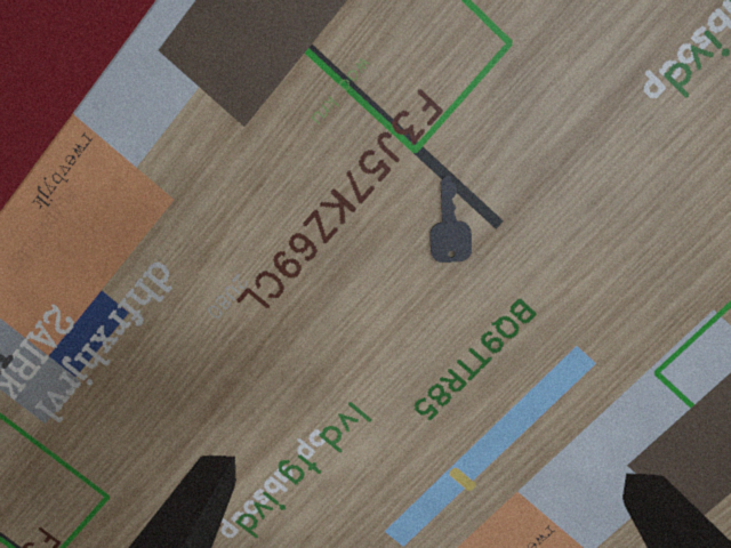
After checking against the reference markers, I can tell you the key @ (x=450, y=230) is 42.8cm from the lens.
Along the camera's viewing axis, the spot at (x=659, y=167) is 41.8cm out.
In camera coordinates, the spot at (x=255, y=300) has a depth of 44.9cm.
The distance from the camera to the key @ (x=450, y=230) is 42.8cm.
